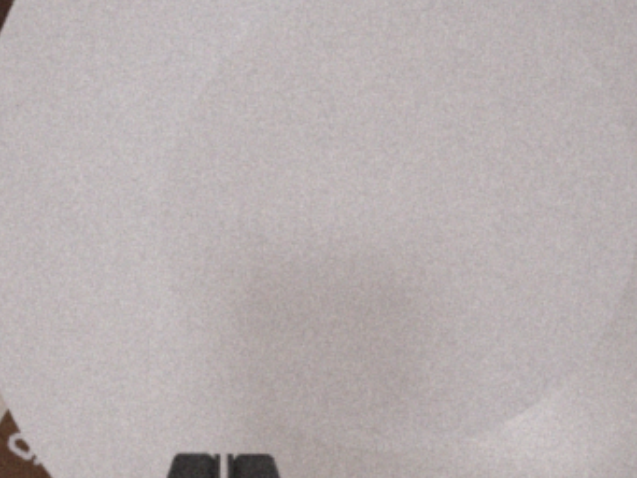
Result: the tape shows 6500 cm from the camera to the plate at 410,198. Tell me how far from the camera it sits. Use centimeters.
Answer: 6500 cm can't be right. It looks like about 22.5 cm.
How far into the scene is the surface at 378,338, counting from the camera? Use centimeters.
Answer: 23 cm
